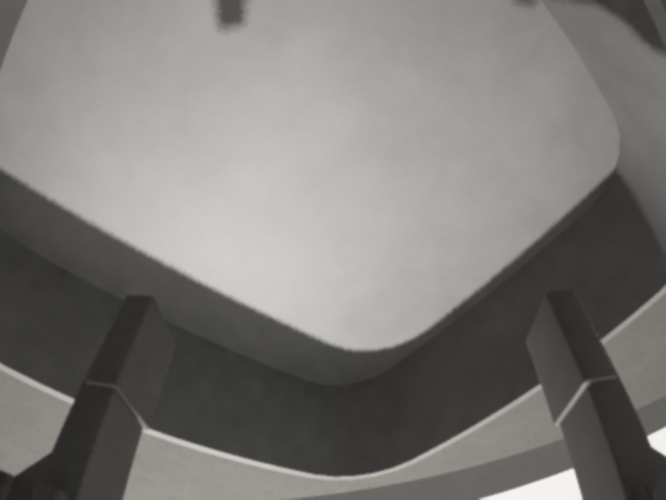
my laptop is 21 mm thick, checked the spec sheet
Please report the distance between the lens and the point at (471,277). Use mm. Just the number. 233
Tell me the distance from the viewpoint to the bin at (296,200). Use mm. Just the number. 190
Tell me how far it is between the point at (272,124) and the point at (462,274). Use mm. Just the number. 137
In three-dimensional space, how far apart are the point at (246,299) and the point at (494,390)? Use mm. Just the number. 148
